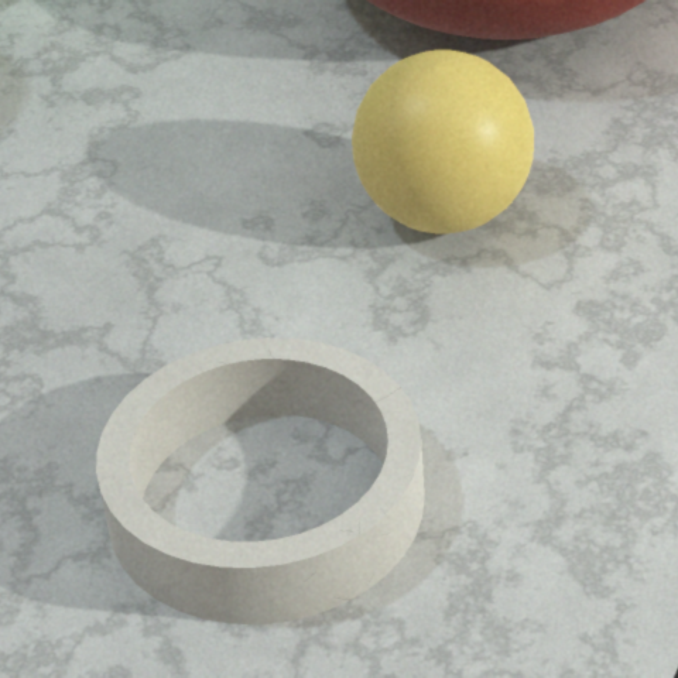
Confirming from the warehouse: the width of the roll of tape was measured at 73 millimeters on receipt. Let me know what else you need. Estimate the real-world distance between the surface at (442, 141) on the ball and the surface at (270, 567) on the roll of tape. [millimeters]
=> 134 millimeters
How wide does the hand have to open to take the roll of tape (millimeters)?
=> 73 millimeters
